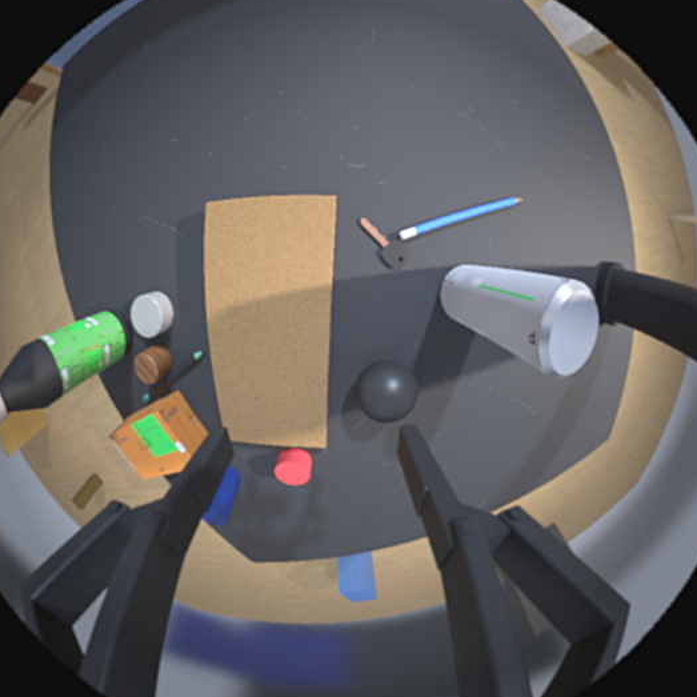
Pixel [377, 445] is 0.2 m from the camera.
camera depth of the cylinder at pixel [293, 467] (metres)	0.183
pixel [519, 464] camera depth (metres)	0.228
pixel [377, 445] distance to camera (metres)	0.2
